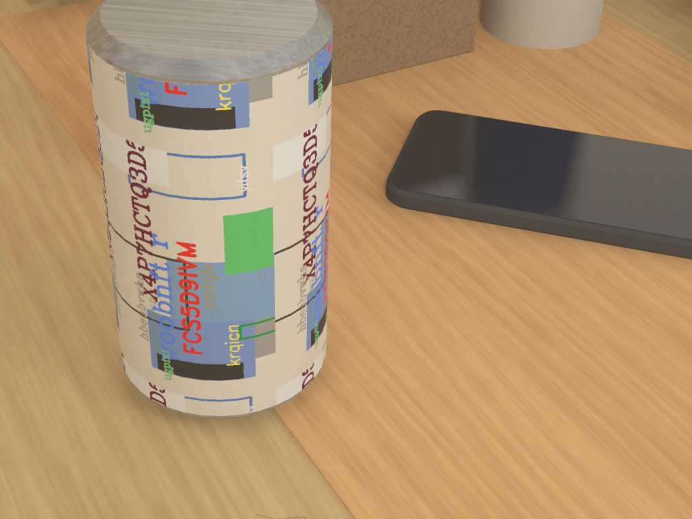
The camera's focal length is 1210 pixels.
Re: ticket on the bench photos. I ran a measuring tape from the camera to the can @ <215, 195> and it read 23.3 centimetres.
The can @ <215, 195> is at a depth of 23.3 centimetres.
